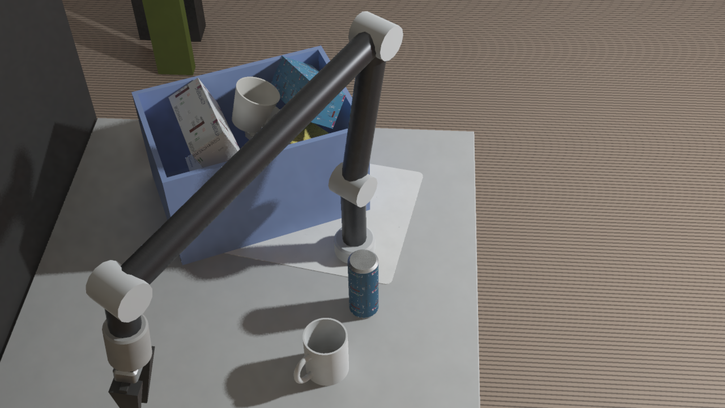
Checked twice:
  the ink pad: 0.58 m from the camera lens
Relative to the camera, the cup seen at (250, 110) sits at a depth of 1.71 m.
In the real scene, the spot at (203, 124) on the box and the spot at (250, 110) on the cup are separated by 0.1 m, point to point.
